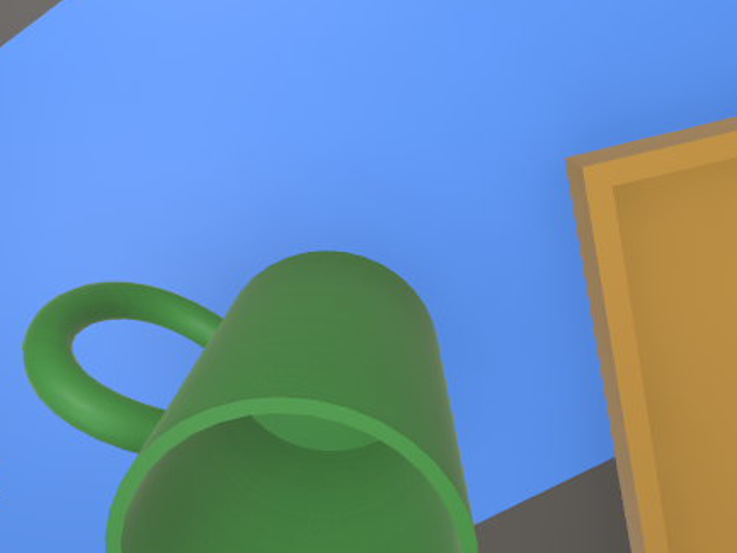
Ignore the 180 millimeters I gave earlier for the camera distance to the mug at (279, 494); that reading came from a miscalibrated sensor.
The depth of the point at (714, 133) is 184 millimeters.
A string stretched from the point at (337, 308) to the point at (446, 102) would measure 72 millimeters.
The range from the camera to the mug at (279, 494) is 200 millimeters.
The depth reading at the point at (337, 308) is 164 millimeters.
